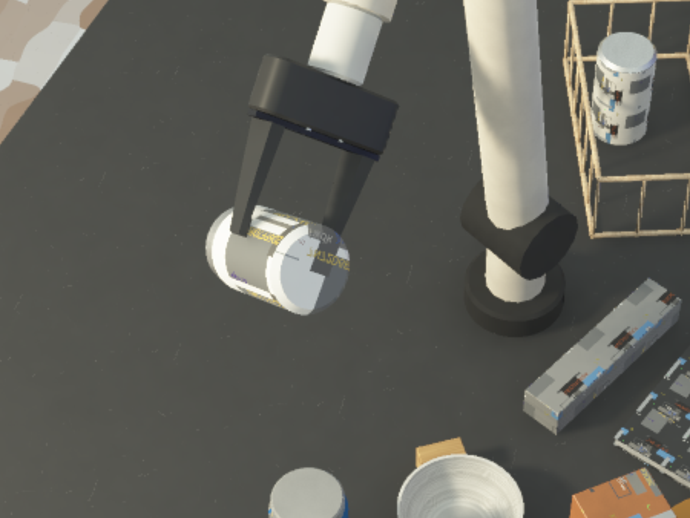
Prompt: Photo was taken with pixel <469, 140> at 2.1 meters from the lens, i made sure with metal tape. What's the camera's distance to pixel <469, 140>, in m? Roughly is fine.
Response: 2.1 meters

